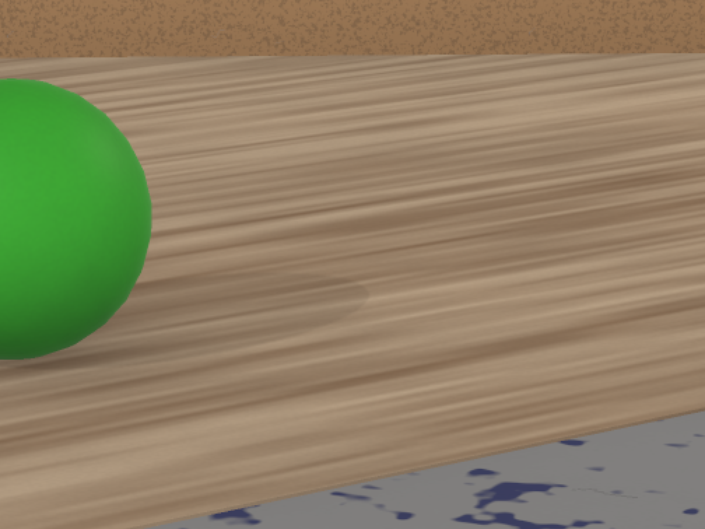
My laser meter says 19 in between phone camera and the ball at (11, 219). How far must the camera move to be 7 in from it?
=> 12 in
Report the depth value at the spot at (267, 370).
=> 19.7 in
